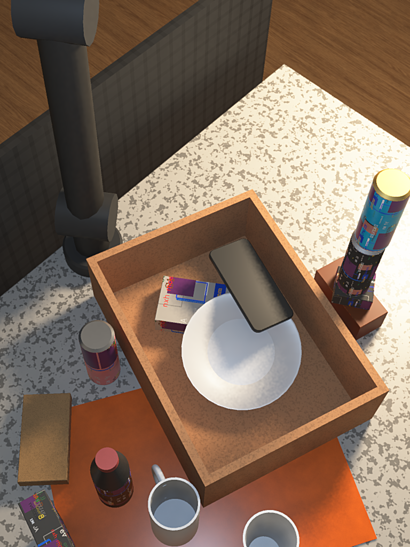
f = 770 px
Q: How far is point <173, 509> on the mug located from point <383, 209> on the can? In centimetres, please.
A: It's about 52.6 cm.
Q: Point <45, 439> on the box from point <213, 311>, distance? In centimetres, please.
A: roughly 32.5 cm
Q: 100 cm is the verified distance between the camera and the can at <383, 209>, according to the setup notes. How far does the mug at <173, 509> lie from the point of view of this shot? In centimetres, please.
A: That's 110.4 cm.
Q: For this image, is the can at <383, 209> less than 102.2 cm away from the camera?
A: Yes
